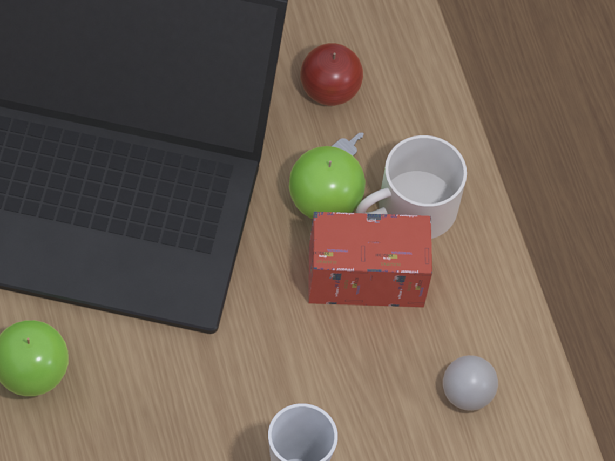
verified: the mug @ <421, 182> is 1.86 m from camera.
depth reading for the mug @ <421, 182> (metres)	1.86
